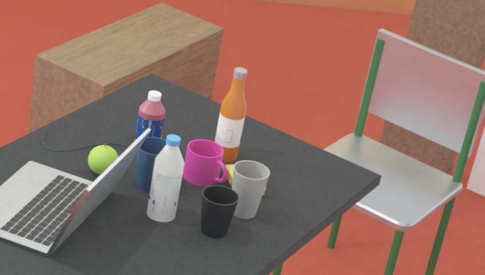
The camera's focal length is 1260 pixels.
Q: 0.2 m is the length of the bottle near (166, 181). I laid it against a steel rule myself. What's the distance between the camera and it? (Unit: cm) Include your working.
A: Actual span = 20.0 cm, as given
Edge pixels: (159, 221), (174, 134)
Apparent span = √((174 - 159)² + (221 - 134)²) = 88 px
Distance from the camera = focal length · actual span / apparent span = 1260 · 20.0 / 88 = 286.4 cm
